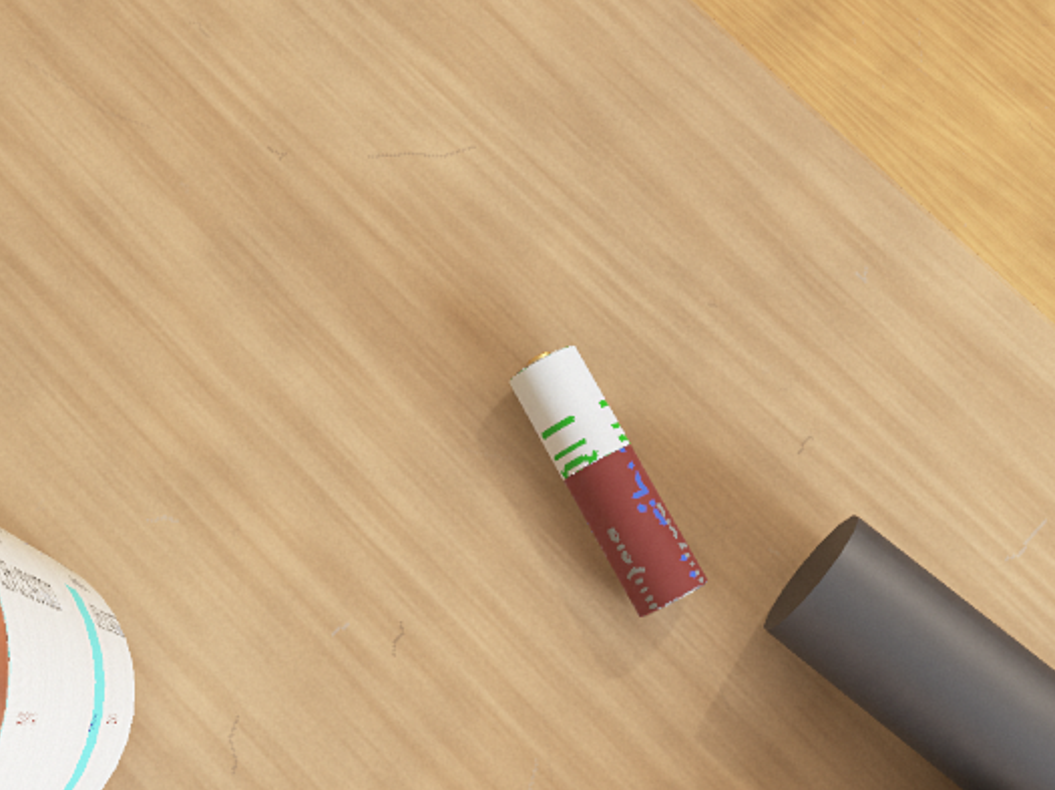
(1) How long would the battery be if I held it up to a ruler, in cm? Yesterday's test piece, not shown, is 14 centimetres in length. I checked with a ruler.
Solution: 5 centimetres
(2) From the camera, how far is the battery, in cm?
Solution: 30 centimetres
